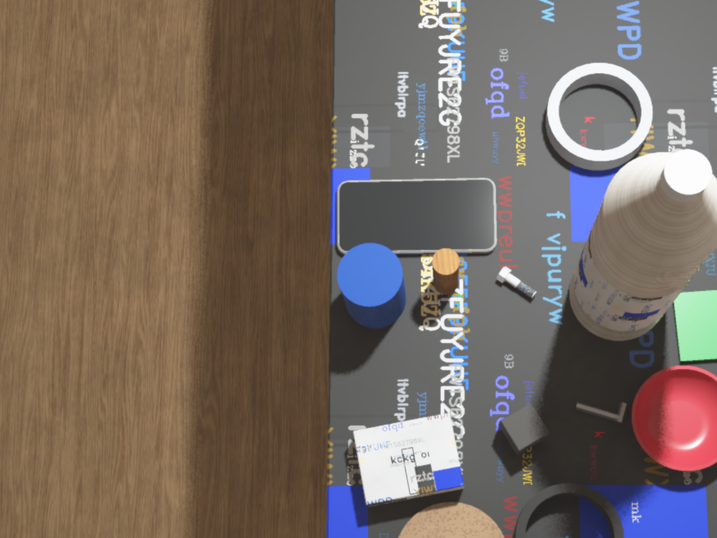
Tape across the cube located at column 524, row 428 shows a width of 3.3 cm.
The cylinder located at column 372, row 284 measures 5.3 cm across.
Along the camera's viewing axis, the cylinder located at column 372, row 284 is 95.7 cm out.
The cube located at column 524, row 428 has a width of 3.3 cm.
